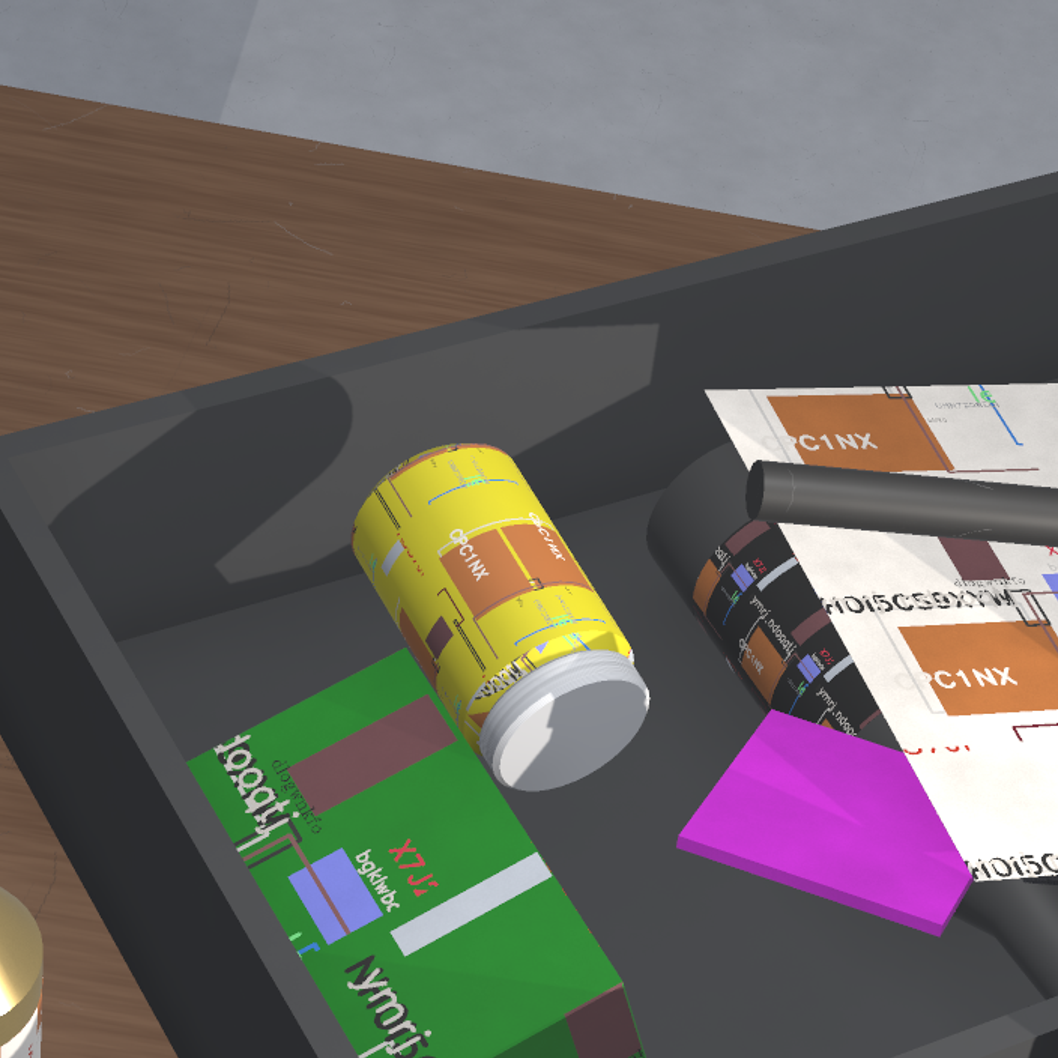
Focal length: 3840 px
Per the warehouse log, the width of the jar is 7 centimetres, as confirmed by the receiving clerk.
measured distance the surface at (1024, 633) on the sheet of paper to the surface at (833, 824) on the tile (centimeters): 15
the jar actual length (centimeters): 14
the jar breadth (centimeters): 7
